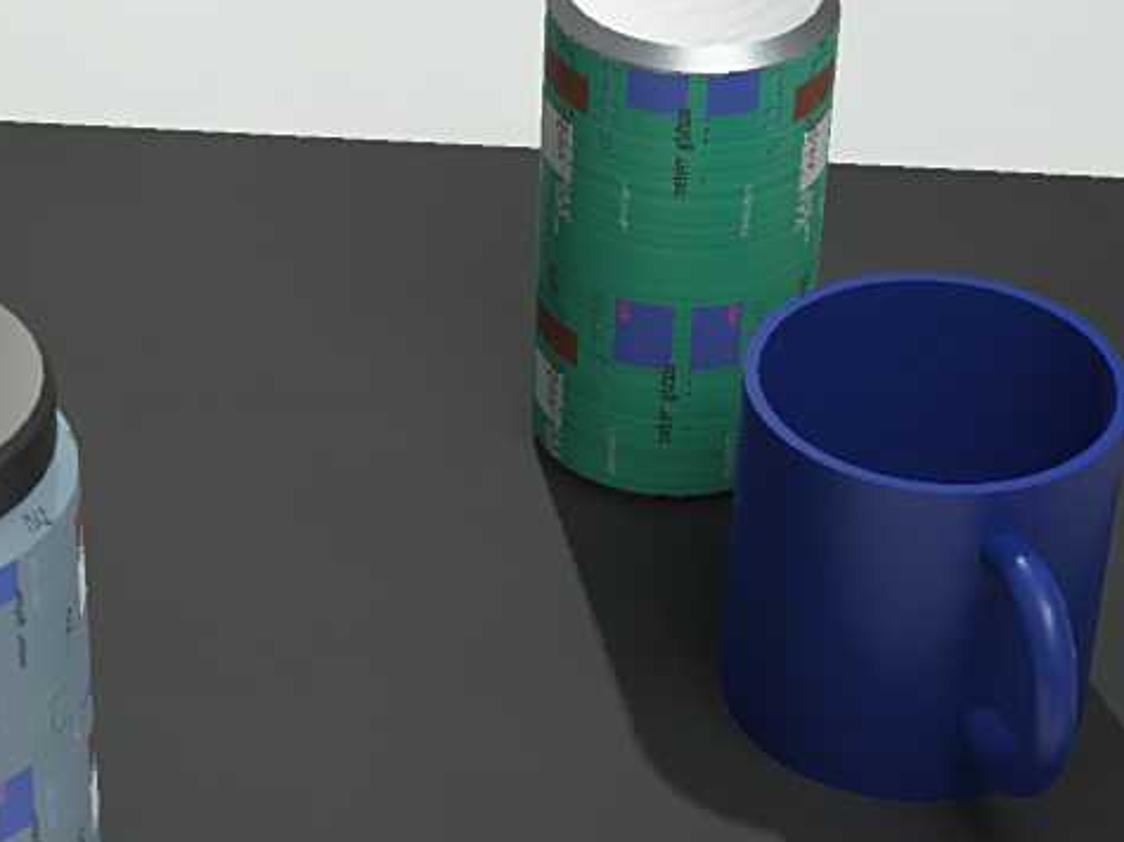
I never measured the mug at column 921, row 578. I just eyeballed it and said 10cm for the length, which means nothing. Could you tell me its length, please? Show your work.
Distance ≈ 83.9 cm
Edges: (891, 797), (949, 275)
Size in pixels = √((949 − 891)² + (797 − 275)²) = 525 px
Focal length ≈ 3870 px
True size = distance × size in pixels ÷ focal length = 83.9 × 525 ÷ 3870 = 11.4 cm
